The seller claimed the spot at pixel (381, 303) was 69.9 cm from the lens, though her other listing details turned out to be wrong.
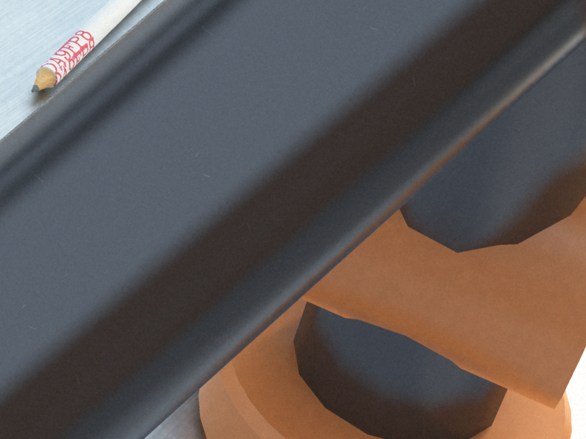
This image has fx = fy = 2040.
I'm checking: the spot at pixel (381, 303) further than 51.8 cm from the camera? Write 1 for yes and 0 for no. 1
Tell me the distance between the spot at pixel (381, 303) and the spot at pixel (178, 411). 11.5 cm
